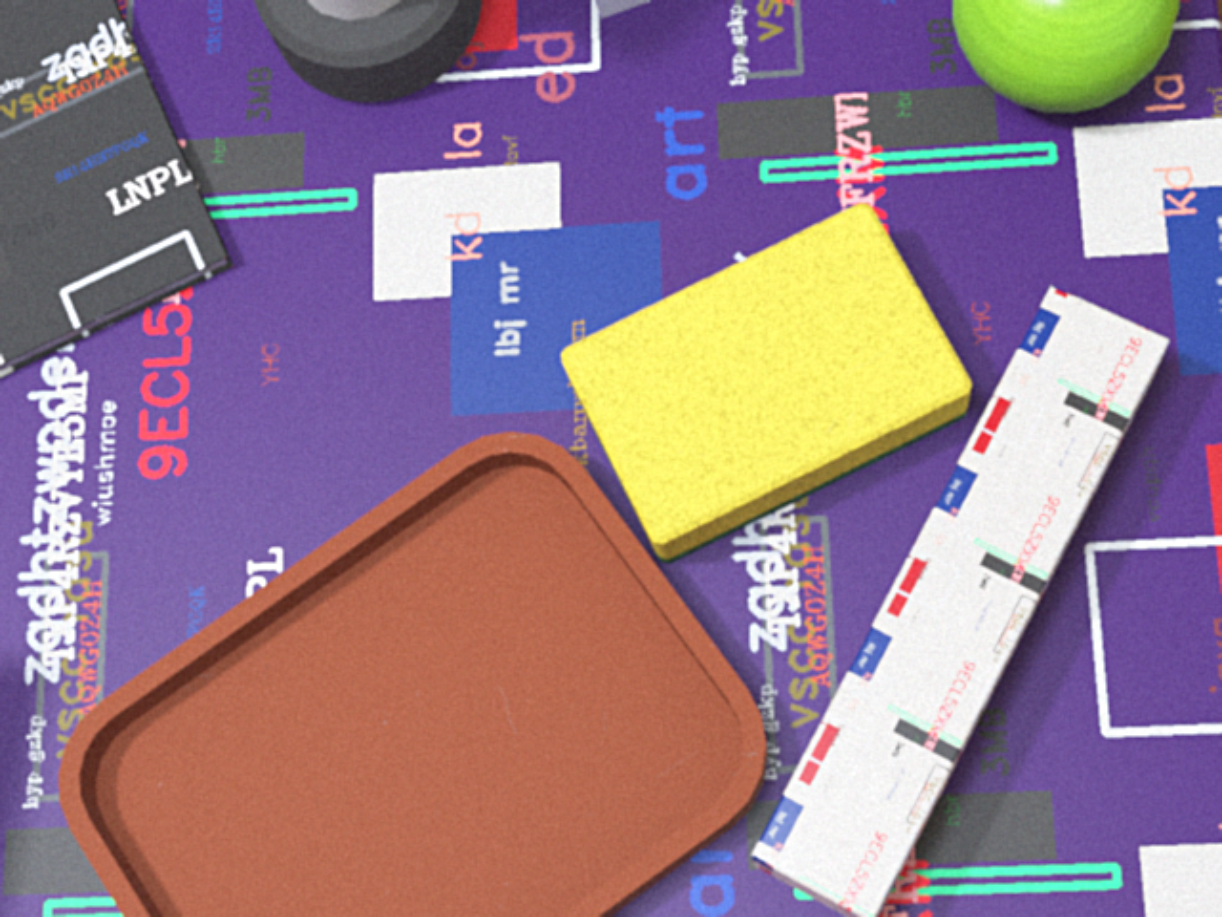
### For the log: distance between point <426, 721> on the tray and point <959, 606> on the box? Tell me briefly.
About 6.9 inches, straight-line.

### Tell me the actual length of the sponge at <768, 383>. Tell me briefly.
Roughly 4.4 inches at its longest.

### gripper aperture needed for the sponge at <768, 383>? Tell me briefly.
About 3.1 inches.

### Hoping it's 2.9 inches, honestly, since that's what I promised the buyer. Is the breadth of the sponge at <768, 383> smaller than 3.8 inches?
Yes

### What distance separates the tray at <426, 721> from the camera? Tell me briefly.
I'd say 27.1 inches.

